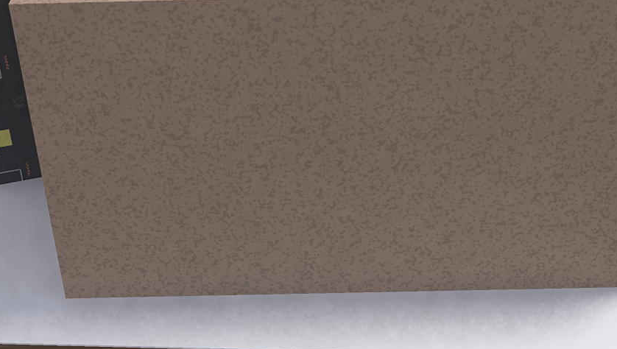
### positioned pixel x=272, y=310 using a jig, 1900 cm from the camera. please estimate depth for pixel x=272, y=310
It looks closer to 74.2 cm, so I'd double-check that 1900 cm.

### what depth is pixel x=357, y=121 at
about 67.9 cm

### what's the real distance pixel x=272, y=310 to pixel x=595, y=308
about 21.5 cm

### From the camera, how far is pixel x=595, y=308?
about 73.5 cm

